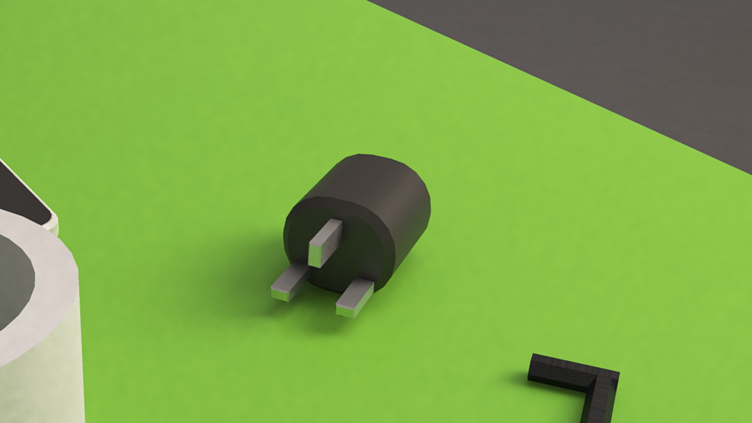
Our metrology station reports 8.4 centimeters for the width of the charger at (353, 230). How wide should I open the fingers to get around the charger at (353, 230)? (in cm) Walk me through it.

True size = 8.4 cm (your figure)
So the width is 8.4 cm.
